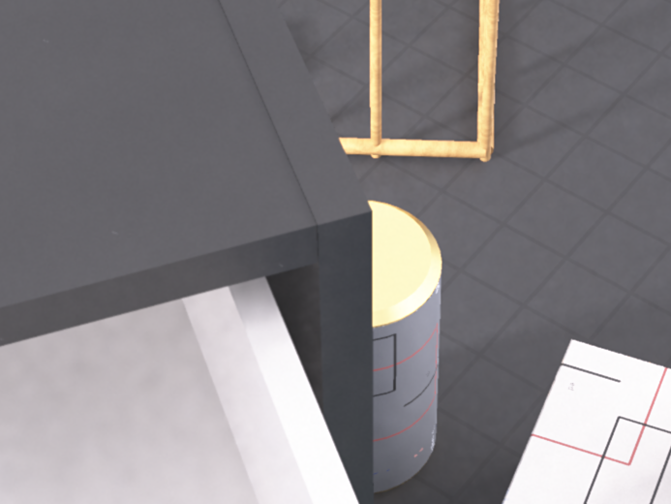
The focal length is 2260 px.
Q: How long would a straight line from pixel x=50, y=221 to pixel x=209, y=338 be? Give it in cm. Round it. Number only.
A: 8
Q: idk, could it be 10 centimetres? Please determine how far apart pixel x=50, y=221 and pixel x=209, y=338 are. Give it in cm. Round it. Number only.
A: 8
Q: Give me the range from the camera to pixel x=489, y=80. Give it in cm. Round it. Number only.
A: 105
